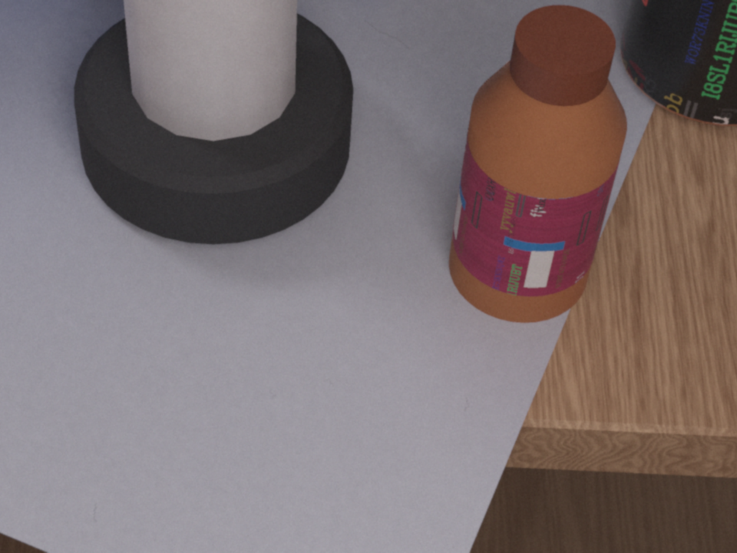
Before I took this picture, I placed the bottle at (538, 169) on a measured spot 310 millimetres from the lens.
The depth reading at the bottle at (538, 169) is 310 millimetres.
